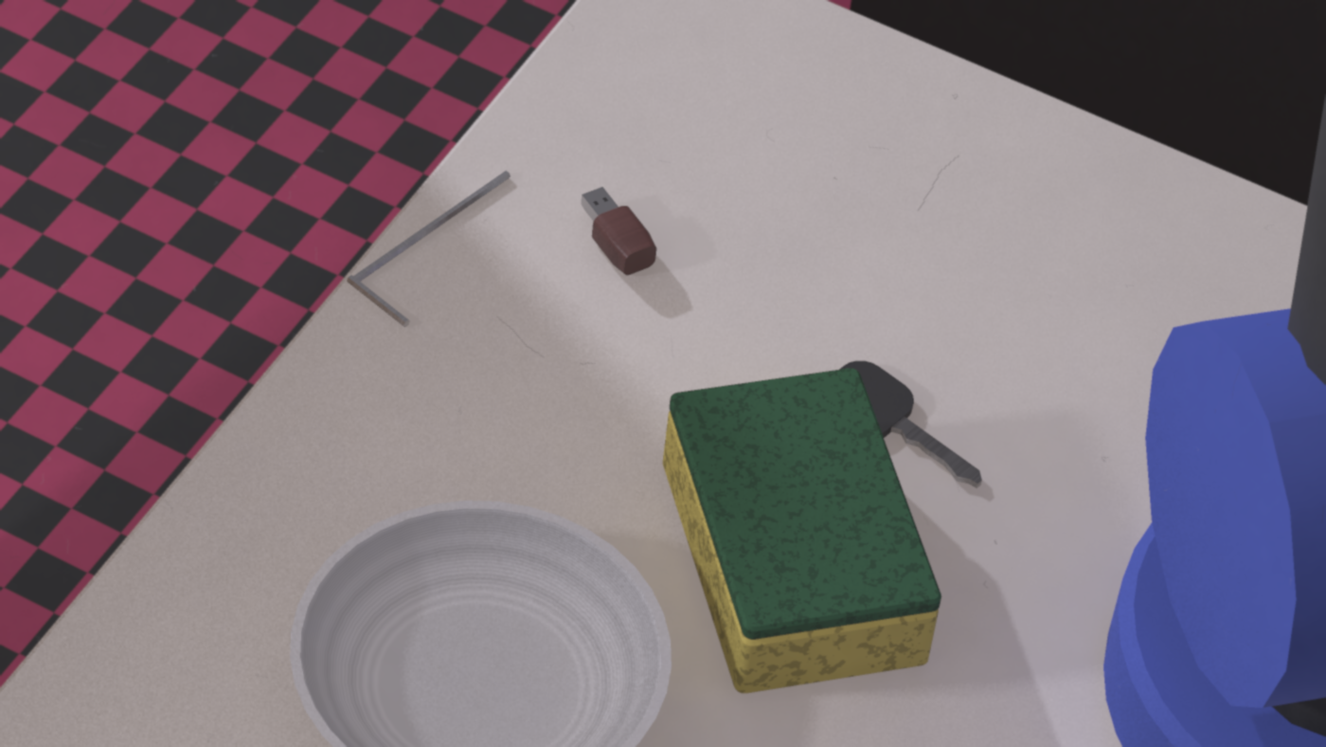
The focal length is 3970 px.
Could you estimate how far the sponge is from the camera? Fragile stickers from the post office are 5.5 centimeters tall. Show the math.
Real size ~ 6.6 cm
Opposite edges: (695, 562), (904, 495)
Size in the image = sqrt((904 - 695)**2 + (562 - 495)**2) = 219 px
Distance = focal length * real size / size in the image = 3970 * 6.6 / 219 = 119.6 cm
